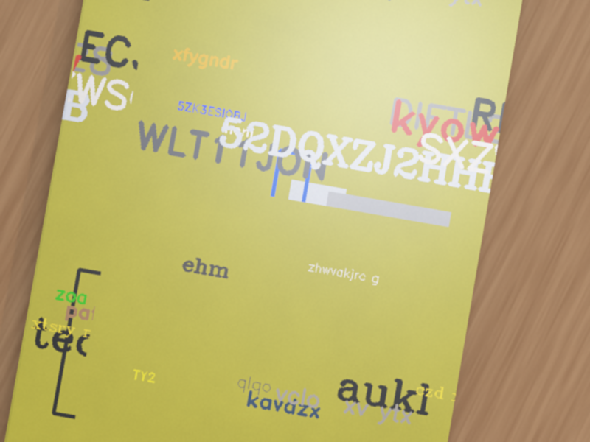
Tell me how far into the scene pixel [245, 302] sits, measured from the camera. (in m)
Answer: 0.465m
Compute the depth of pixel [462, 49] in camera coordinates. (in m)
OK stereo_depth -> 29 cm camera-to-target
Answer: 0.29m
